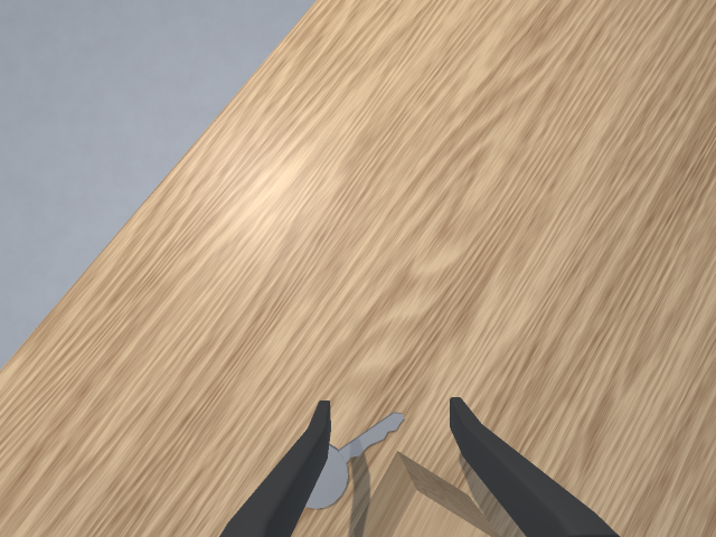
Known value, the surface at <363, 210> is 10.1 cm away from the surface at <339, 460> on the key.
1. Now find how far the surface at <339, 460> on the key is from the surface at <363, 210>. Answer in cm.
10.1 cm
